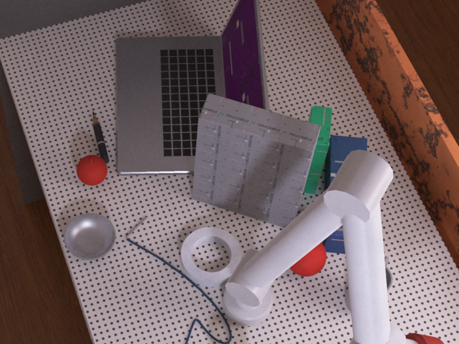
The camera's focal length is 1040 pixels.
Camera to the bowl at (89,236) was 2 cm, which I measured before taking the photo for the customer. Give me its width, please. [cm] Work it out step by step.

2 cm can't be right, so I'll go by the picture.
Depth ≈ 197.6 cm
Endpoints: (63, 236), (115, 236)
Span in the image = 115 - 63 = 52 px
True span = depth × span in the image / focal length = 197.6 × 52 / 1040 = 9.9 cm
